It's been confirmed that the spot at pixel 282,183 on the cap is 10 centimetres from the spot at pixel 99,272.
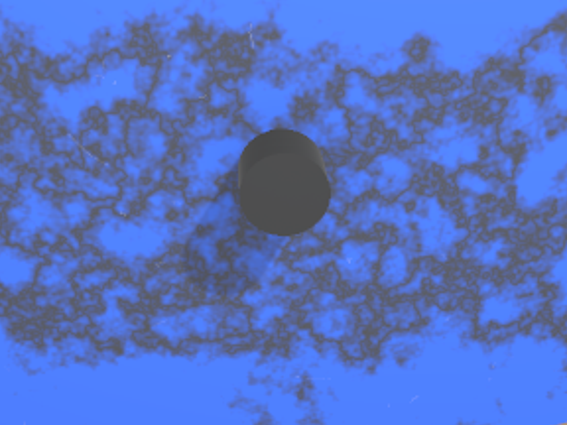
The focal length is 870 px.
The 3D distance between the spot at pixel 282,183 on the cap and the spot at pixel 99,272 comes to 10 centimetres.
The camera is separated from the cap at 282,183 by 34 centimetres.
